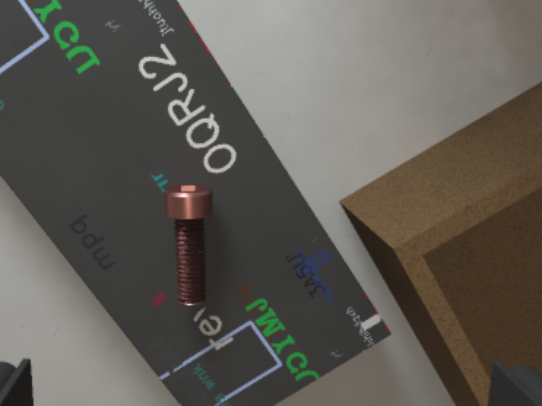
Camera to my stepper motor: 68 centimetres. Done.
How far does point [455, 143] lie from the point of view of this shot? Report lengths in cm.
24
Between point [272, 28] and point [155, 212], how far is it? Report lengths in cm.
9.5
